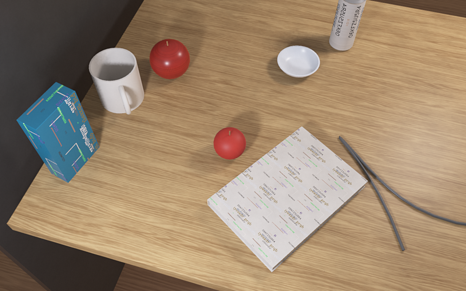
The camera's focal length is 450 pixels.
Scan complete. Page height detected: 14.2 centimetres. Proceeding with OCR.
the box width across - 9.6 centimetres
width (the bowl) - 8.9 centimetres
